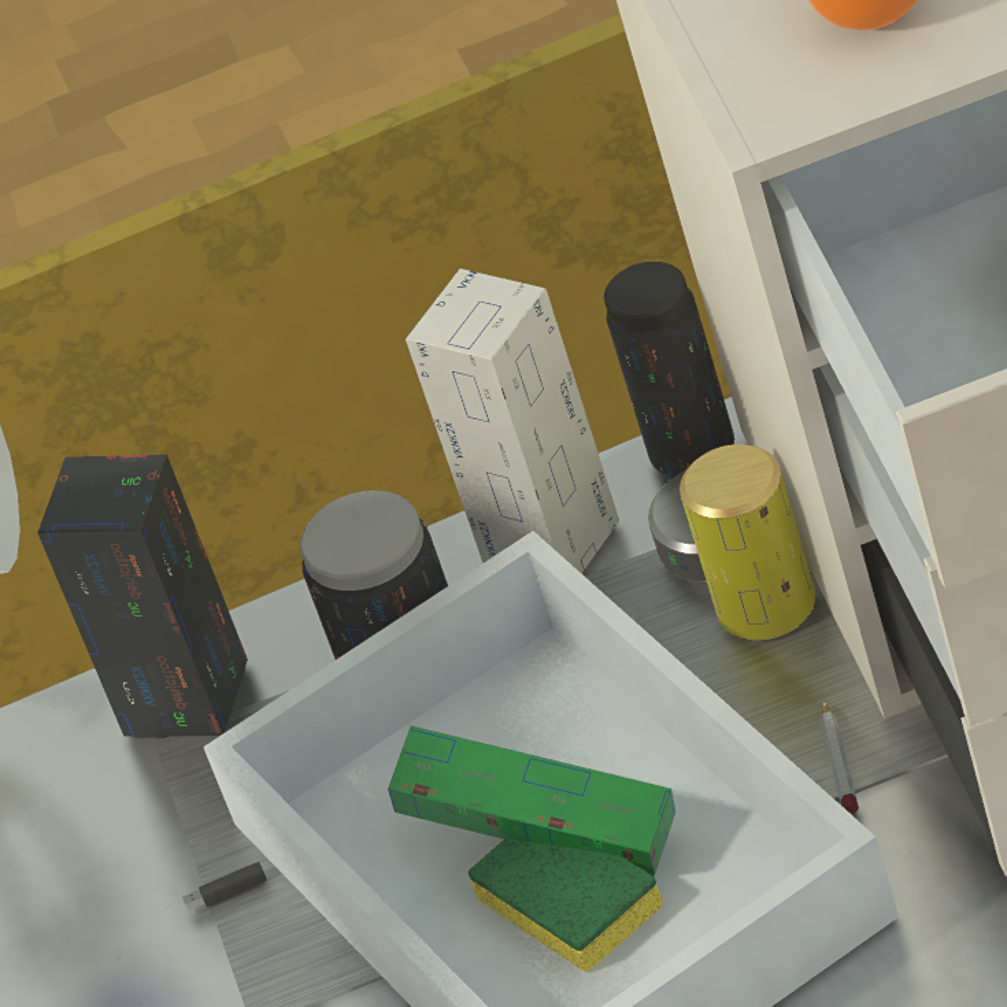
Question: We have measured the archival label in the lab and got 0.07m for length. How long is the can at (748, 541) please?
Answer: ~0.13m

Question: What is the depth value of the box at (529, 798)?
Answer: ~3.3m

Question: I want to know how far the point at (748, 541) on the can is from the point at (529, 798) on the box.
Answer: ~0.22m

